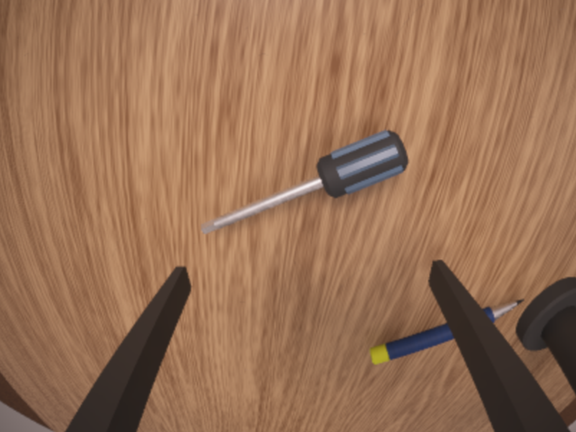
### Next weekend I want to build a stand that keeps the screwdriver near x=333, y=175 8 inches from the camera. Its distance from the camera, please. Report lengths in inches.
6.2

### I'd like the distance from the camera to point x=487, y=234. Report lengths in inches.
7.8

